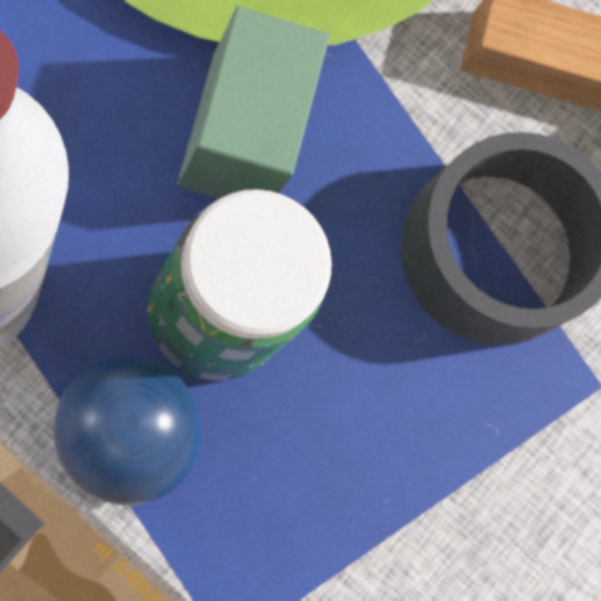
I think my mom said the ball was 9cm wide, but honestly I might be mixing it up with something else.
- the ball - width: 6cm.
